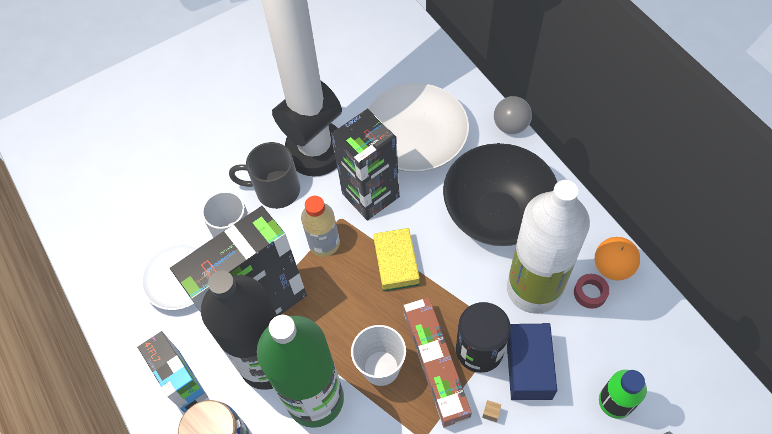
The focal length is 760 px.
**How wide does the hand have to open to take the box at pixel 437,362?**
4.4 centimeters

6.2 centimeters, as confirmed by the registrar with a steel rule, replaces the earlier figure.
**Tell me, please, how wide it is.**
6.2 centimeters

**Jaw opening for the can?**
9.7 centimeters

